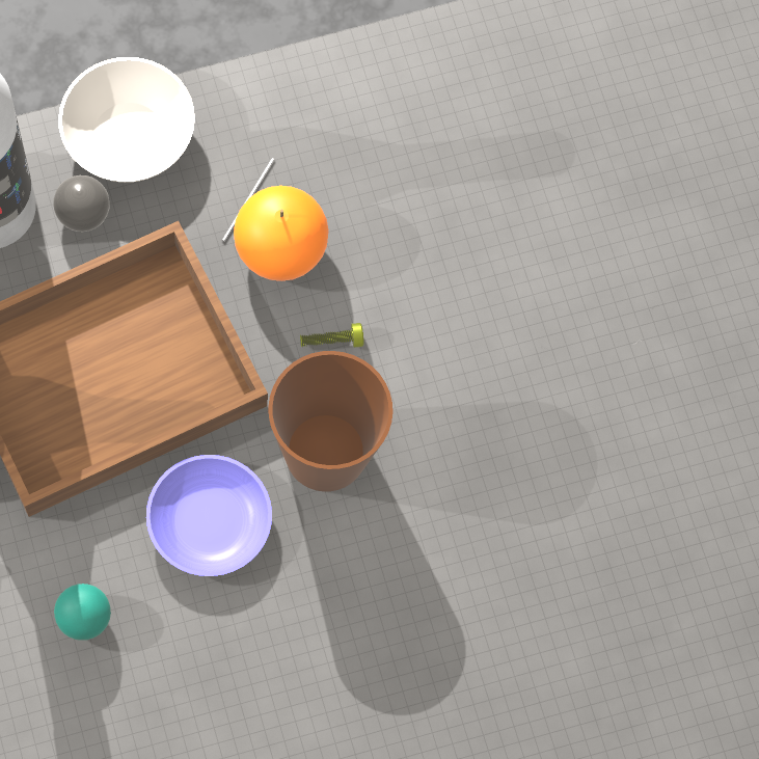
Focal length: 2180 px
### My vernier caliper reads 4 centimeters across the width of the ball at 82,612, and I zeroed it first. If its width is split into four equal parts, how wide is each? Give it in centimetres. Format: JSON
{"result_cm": 1}

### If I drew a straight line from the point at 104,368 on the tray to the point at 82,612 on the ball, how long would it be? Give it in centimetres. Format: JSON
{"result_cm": 20}

